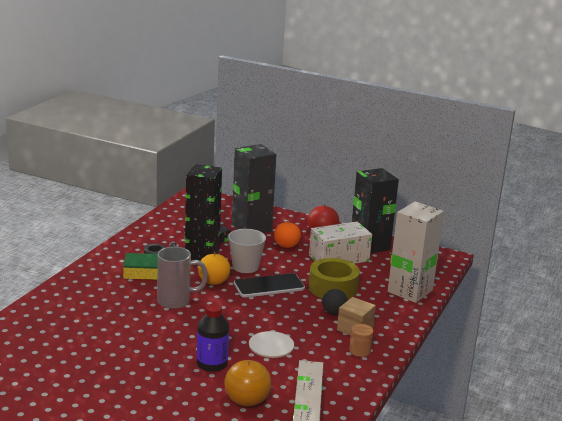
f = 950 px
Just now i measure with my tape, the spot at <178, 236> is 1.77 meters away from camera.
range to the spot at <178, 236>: 1.77 meters.
